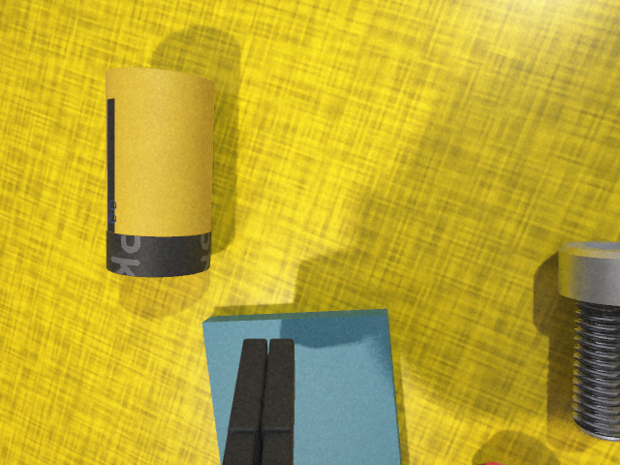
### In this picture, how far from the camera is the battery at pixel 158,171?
0.134 meters

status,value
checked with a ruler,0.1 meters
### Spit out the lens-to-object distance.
0.1 meters

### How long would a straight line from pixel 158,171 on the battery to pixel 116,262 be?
0.023 meters

